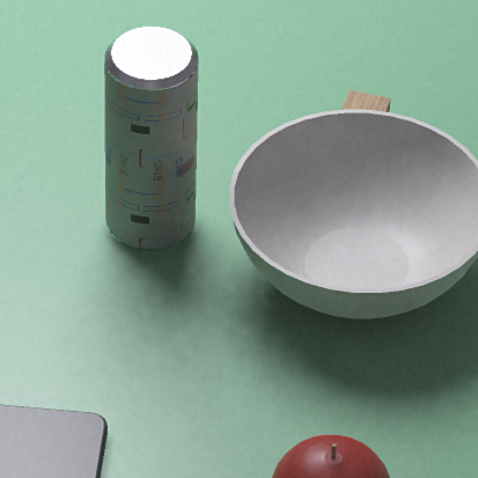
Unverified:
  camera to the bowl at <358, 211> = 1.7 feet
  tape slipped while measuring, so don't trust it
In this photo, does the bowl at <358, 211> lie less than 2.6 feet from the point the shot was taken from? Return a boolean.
false
